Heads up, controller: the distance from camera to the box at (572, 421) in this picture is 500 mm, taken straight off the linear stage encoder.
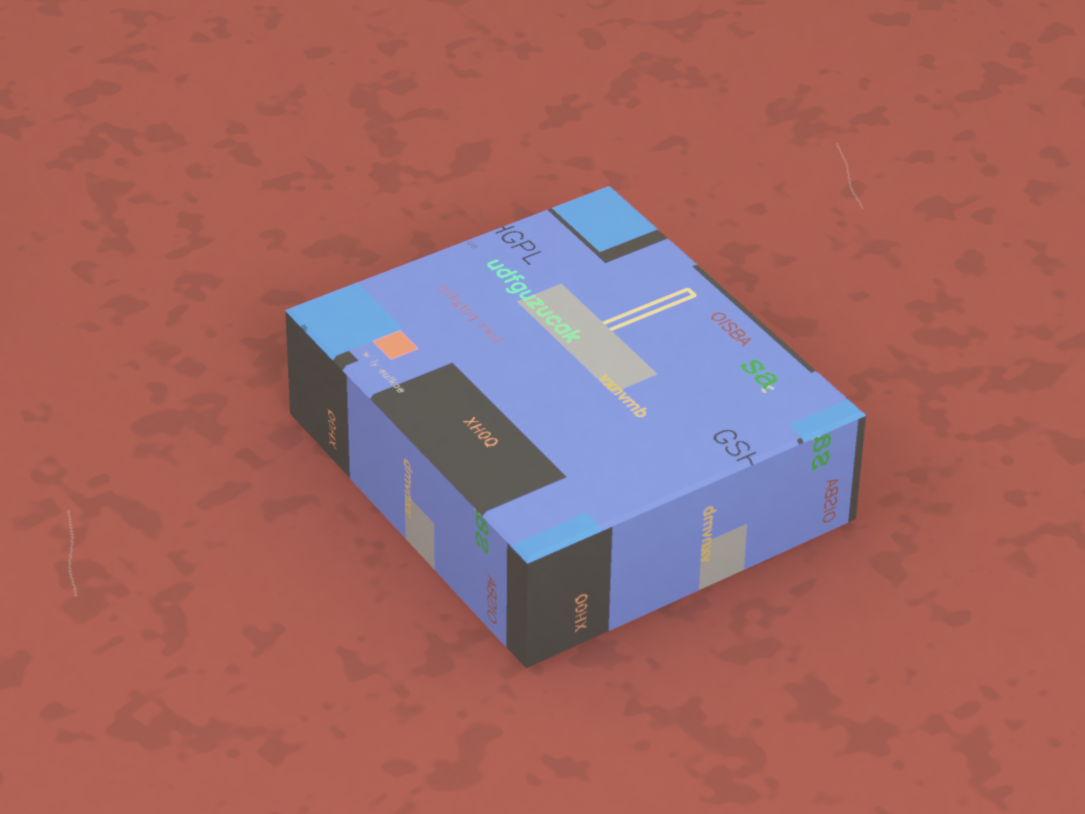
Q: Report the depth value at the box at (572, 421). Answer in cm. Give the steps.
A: Depth: about 50.0 cm, as given
No estimate is needed, so the answer is 50.0 cm.
